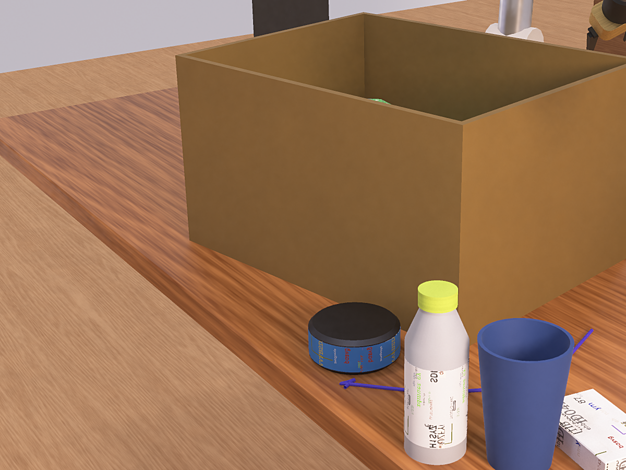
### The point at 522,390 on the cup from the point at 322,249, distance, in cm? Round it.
About 36 centimeters.

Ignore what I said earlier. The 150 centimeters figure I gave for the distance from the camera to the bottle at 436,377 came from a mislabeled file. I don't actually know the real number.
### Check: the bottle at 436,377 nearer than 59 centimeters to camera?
No.

